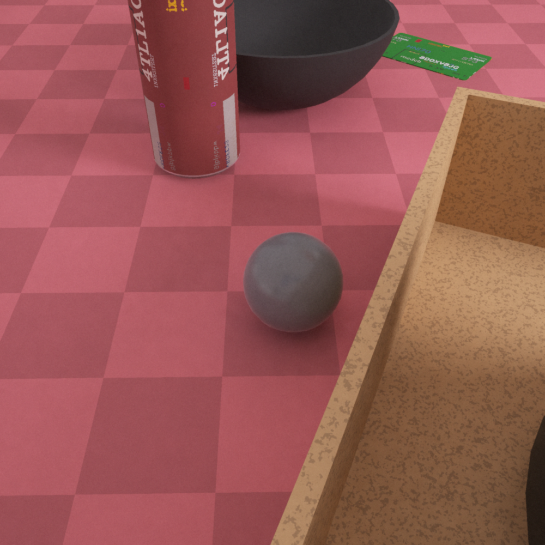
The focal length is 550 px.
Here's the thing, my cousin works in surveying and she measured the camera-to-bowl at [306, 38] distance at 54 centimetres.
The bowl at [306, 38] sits 54 centimetres from the camera.
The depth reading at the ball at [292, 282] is 26.5 centimetres.
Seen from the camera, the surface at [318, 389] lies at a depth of 27.4 centimetres.
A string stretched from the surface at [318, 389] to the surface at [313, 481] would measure 13 centimetres.
